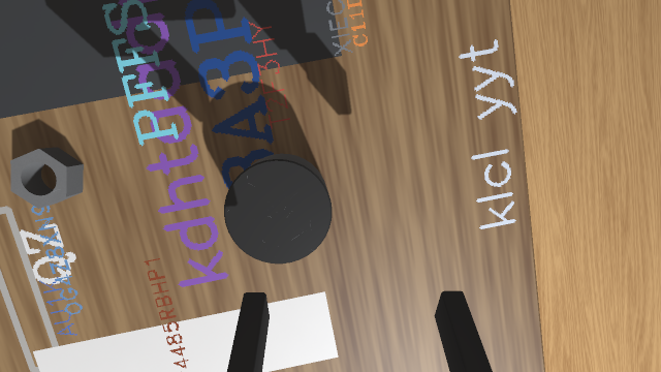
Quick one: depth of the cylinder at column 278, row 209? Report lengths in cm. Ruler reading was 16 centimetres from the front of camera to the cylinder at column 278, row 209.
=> 16
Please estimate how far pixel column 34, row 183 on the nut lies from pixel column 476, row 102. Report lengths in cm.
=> 22.8
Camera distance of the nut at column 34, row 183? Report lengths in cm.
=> 17.9
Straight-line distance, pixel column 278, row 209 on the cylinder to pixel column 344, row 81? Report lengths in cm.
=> 7.6
